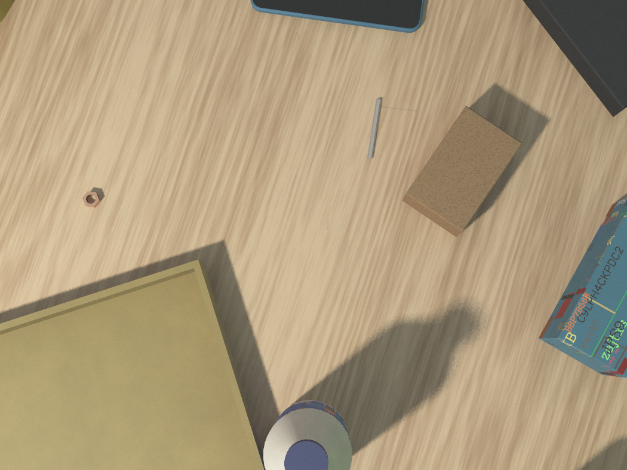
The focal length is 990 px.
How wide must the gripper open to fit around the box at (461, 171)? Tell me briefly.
It's about 5.6 cm across.
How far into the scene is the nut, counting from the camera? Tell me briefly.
The depth is 86 cm.
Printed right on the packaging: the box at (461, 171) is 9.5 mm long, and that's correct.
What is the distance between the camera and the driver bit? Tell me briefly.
86.7 cm.
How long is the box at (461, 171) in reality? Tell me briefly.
9.5 mm can't be right. It looks like about 9.5 cm.
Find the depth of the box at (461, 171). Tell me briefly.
Close to 82.4 cm.
